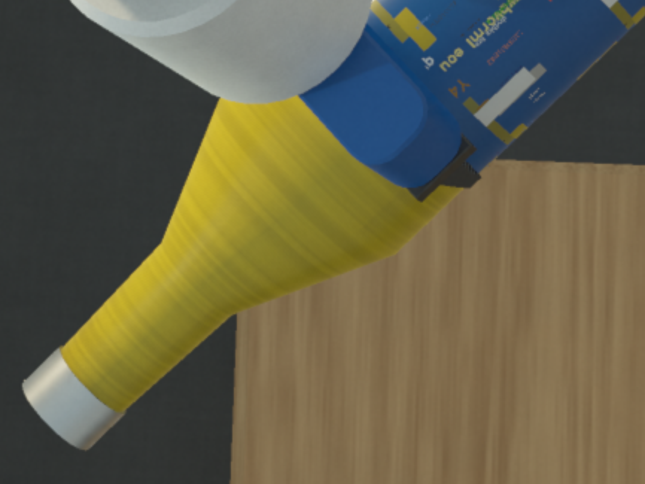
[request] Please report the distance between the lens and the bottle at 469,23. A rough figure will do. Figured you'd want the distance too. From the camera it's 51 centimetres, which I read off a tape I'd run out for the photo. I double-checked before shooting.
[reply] 51 centimetres from the camera.
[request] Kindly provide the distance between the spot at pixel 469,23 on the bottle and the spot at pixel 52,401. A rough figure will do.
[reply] Straight line: 13 centimetres.
